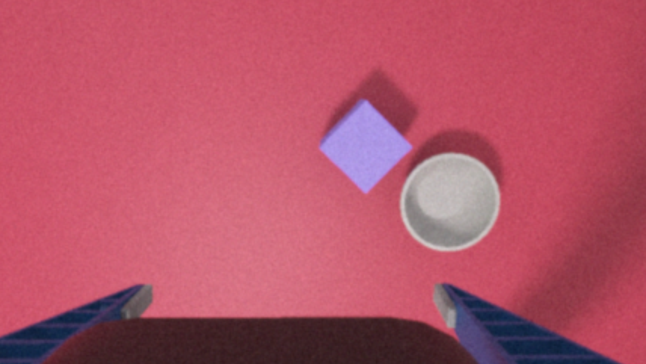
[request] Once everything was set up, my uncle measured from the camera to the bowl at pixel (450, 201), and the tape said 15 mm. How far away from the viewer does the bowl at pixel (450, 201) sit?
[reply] About 454 mm, going by the photo. Is 15 mm a typo?
